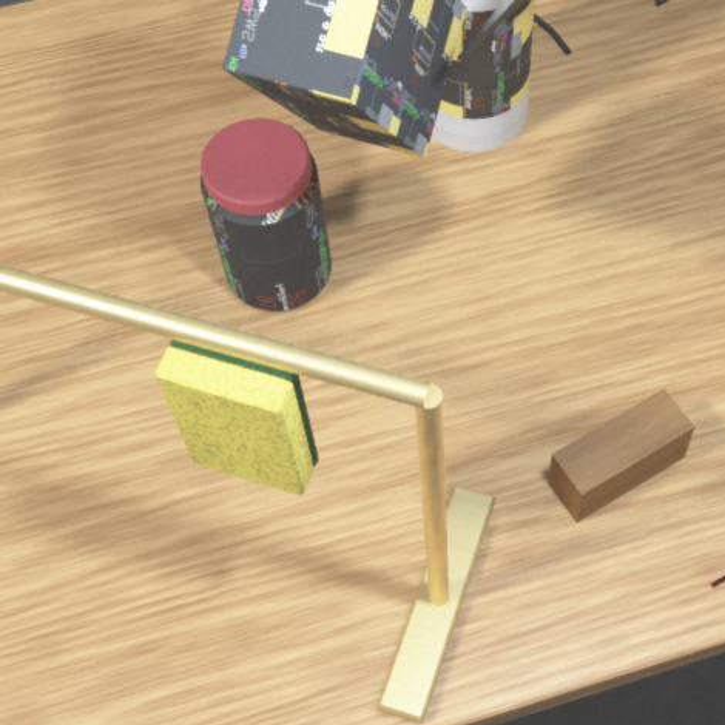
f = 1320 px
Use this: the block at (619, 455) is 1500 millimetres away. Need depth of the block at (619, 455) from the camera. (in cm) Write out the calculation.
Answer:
Distance ≈ 150.0 cm (as stated)
So the depth is 150.0 cm.
